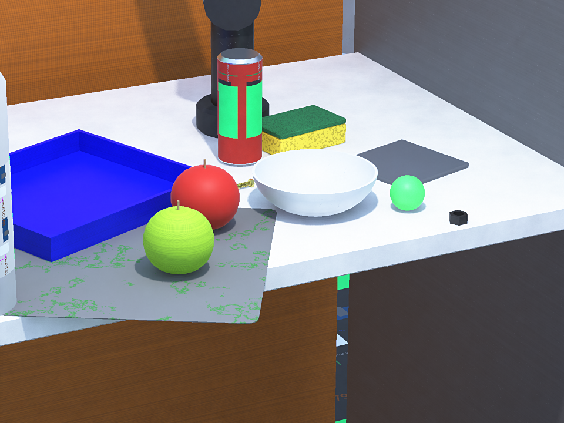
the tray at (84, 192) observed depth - 2.24 meters
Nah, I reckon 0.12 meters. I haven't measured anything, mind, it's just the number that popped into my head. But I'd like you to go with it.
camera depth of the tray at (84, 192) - 2.24 meters
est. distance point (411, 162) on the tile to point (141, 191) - 0.33 meters
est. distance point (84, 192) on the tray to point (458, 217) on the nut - 0.43 meters
